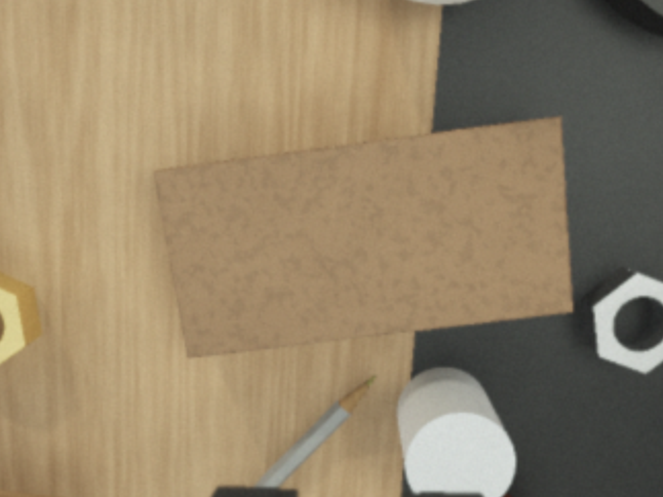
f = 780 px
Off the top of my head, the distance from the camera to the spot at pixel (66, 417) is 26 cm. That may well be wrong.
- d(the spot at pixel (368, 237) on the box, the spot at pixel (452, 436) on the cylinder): 7 cm
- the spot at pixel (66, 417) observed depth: 31 cm
